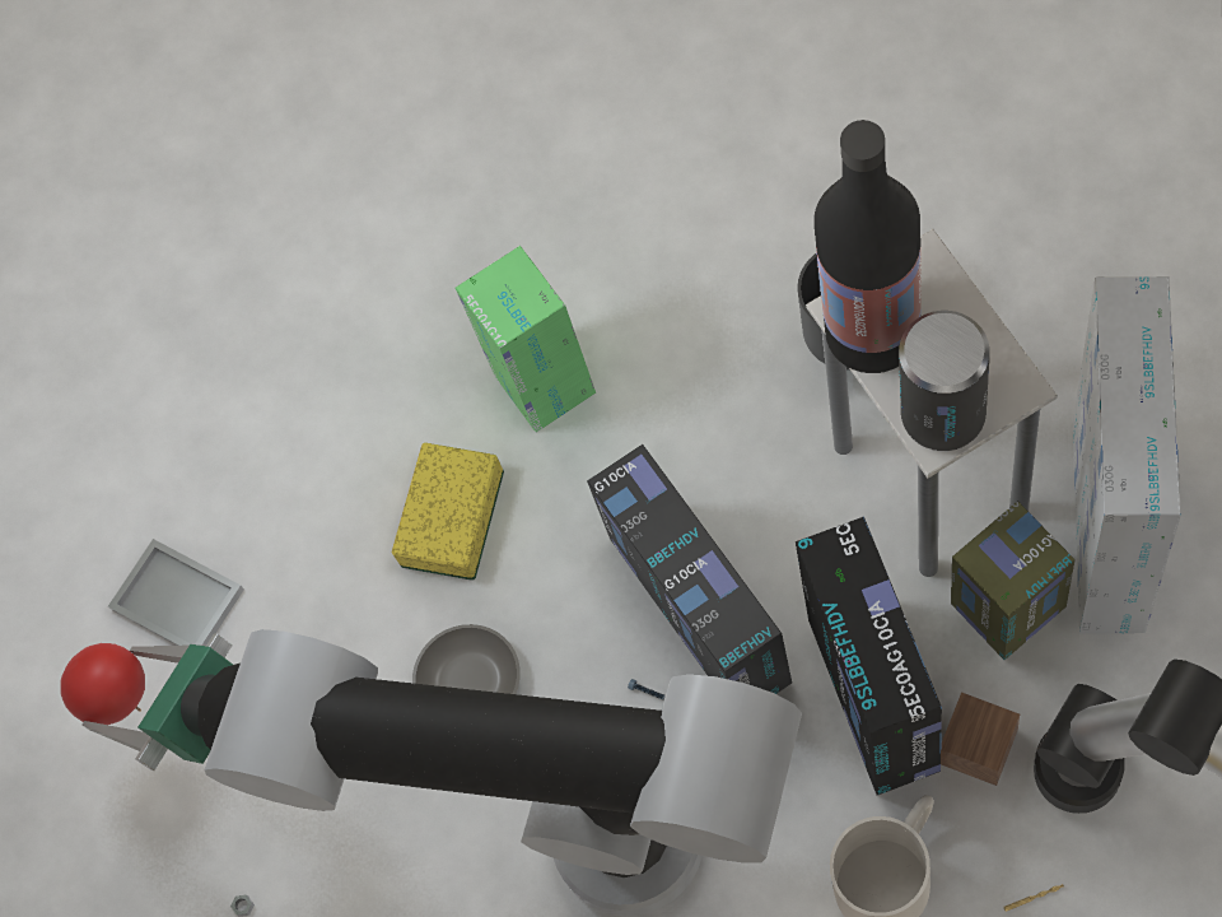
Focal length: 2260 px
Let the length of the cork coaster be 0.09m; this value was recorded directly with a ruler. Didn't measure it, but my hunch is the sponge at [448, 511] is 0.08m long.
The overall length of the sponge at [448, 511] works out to 0.11m.
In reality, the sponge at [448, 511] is 0.08m wide.
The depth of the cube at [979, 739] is 1.89m.
